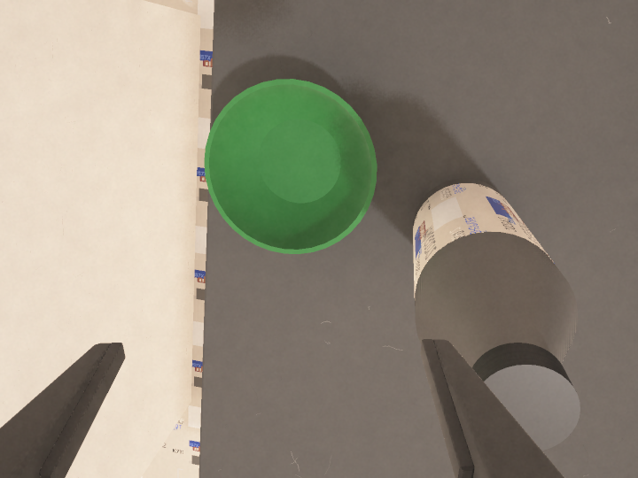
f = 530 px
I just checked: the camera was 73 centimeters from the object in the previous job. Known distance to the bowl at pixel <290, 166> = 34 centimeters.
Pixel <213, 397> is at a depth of 40.9 centimeters.
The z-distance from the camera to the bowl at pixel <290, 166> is 34 centimeters.
